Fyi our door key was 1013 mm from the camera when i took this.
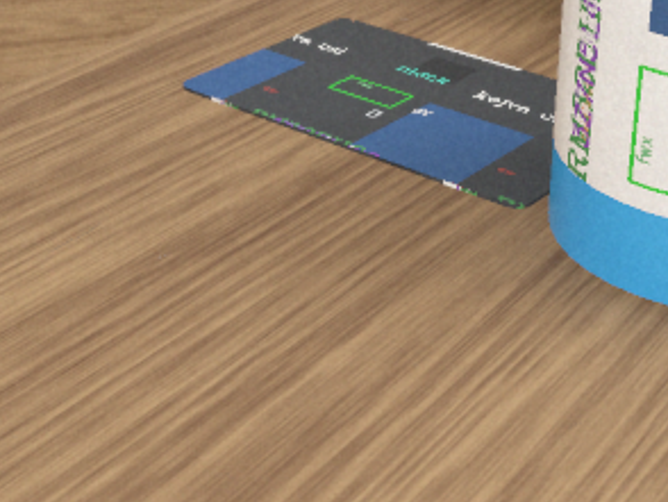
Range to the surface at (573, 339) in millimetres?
about 203 mm
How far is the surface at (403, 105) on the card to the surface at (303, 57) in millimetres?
about 33 mm
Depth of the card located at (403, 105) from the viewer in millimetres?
about 276 mm
